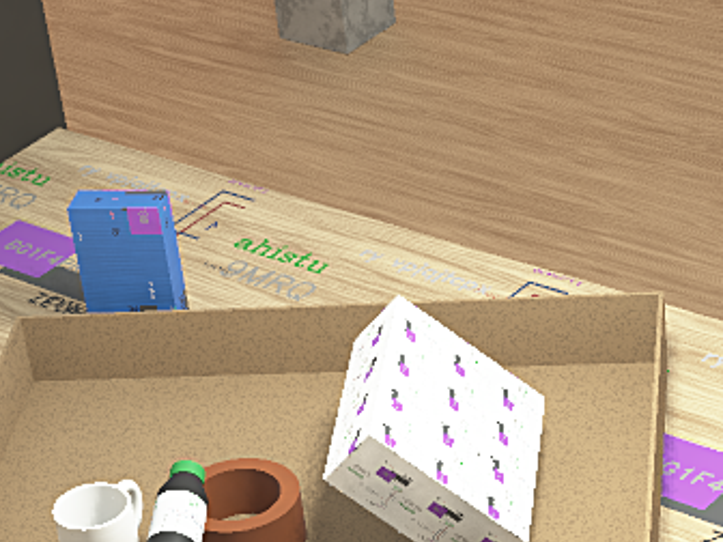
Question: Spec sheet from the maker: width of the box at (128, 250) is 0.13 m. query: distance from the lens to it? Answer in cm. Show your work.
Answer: True size ≈ 13.0 cm (as stated)
Endpoints: (78, 259), (175, 242)
Size in the image = sqrt((175 - 78)^2 + (259 - 242)^2) = 98 px
Focal length ≈ 2620 px
Distance = focal length * true size / size in the image = 2620 * 13.0 / 98 = 347.6 cm
